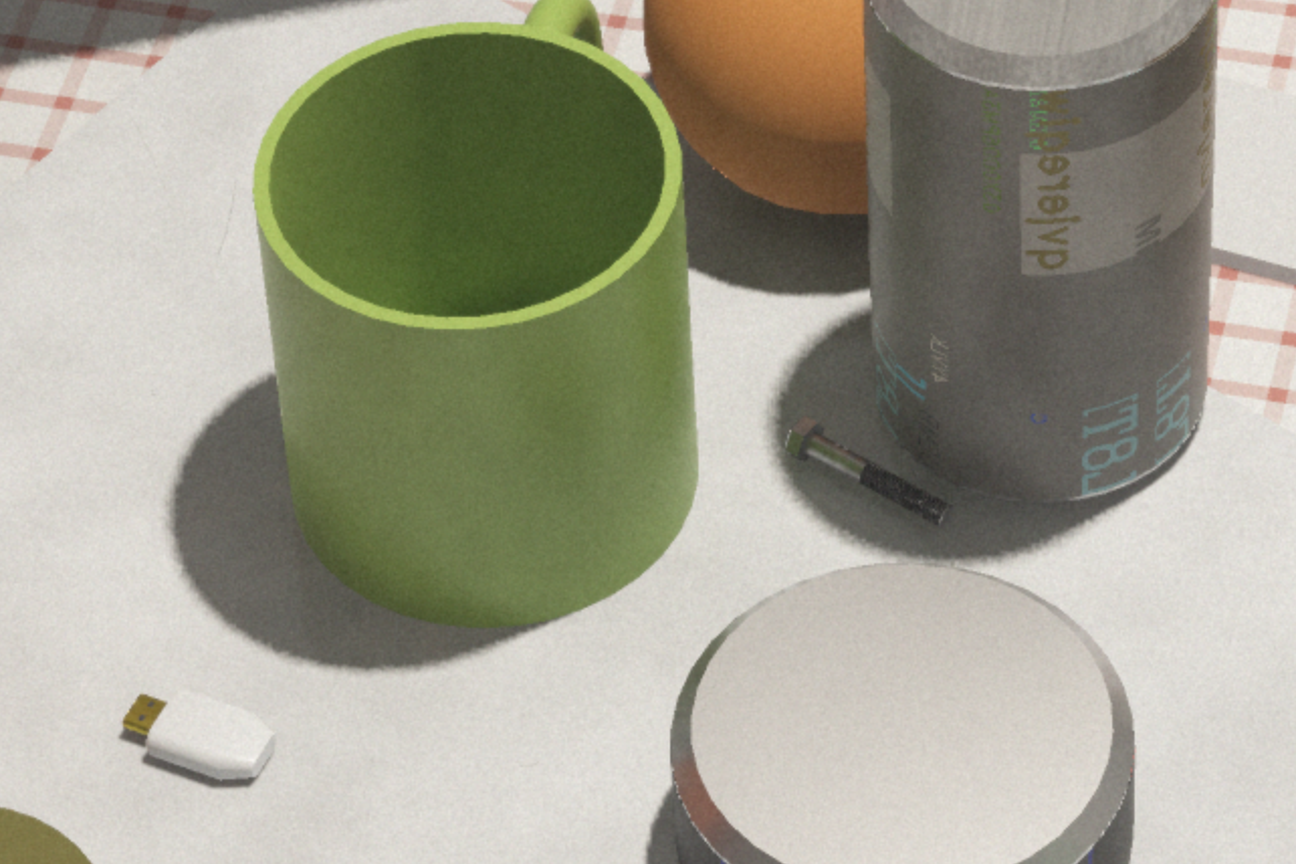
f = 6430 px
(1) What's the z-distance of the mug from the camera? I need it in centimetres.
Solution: 119.4 centimeters.
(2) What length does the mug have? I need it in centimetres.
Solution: 11.6 centimeters.
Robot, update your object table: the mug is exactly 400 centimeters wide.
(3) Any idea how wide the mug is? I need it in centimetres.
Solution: 400 centimeters can't be right. It looks like about 7.9 centimeters.
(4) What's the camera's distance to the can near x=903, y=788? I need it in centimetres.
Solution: 116.2 centimeters.
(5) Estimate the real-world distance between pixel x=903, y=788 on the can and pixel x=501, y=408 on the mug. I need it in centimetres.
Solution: 10.5 centimeters.
